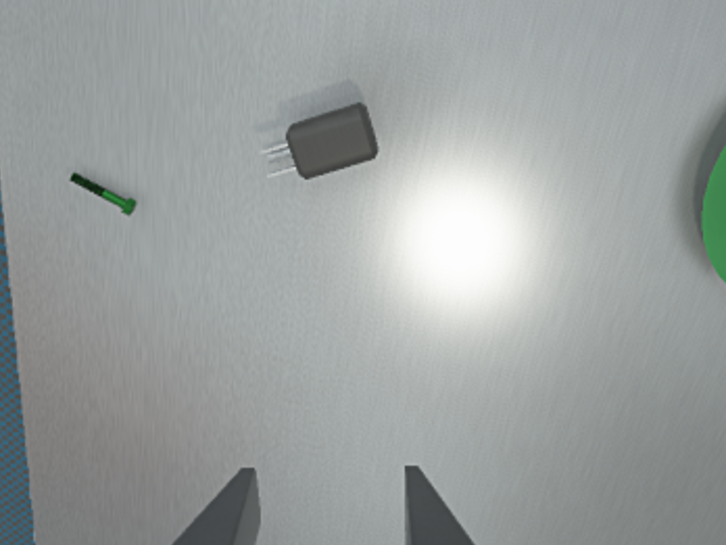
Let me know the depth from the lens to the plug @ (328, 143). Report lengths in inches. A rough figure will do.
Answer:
13 inches.
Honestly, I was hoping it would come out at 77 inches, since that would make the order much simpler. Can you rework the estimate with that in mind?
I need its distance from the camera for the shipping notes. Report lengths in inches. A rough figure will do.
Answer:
Somewhere near 13 inches.
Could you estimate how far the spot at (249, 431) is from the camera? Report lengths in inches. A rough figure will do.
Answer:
It's 17 inches away.
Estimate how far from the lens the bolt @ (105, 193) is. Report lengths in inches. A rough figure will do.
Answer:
Roughly 14 inches.
